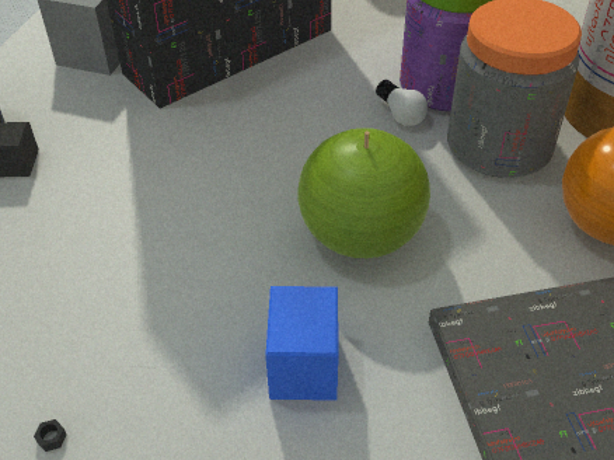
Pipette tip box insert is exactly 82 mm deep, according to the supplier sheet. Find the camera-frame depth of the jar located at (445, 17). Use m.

Roughly 0.51 meters from the viewpoint.

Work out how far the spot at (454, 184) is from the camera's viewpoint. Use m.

Roughly 0.515 meters.

